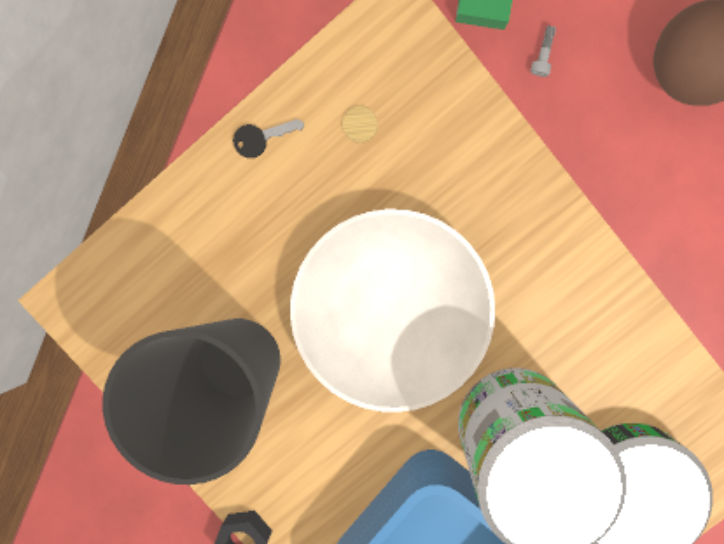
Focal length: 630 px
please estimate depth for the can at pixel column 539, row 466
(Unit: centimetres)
29.6 centimeters

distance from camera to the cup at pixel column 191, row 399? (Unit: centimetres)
38.1 centimeters

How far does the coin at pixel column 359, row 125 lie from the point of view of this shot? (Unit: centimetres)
39.5 centimeters

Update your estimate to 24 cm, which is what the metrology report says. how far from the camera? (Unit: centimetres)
24 centimeters

